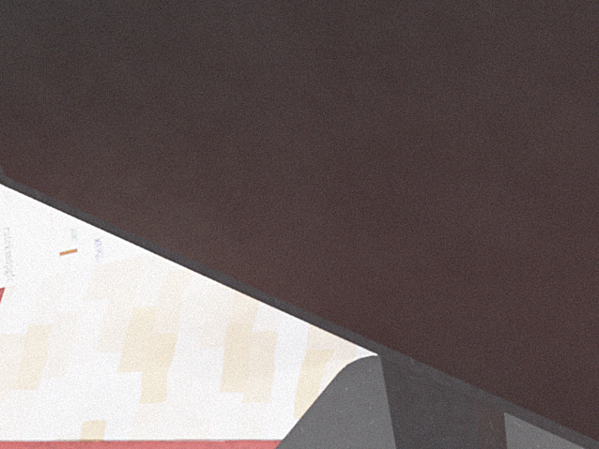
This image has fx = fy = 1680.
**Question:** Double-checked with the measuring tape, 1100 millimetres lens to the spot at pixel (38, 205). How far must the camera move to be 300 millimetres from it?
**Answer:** 800 millimetres

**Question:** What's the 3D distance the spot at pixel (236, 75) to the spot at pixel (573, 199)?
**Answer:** 161 millimetres

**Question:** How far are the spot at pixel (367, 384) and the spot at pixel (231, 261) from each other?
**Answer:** 165 millimetres

